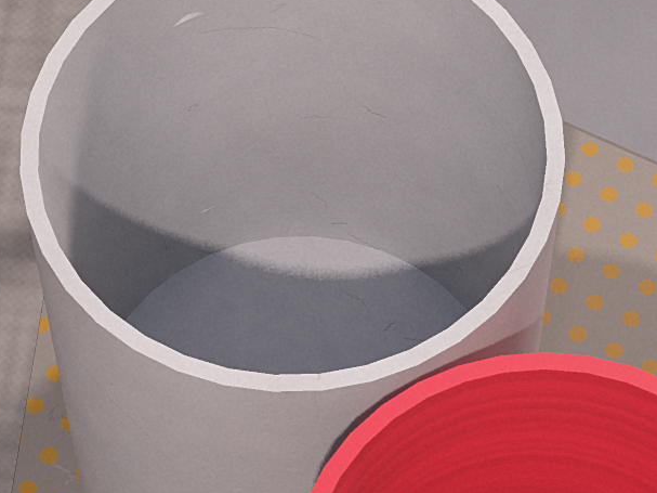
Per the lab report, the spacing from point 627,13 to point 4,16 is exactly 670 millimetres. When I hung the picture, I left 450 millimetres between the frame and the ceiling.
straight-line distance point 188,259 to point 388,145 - 43 millimetres
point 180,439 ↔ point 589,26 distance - 768 millimetres
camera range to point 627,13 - 1104 millimetres
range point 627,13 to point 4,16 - 670 millimetres
